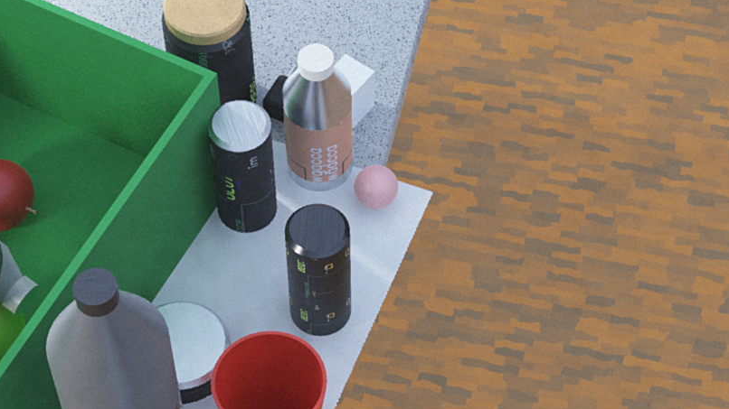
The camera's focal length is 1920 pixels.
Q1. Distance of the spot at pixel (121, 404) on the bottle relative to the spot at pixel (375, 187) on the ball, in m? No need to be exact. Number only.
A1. 0.4

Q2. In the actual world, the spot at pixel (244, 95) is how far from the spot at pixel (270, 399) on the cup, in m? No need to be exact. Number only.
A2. 0.3

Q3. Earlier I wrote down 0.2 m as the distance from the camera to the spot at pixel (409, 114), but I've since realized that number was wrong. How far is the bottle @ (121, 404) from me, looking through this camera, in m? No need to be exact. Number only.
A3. 1.4

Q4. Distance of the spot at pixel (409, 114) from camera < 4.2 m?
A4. yes

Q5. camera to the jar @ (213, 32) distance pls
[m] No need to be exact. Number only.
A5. 1.7

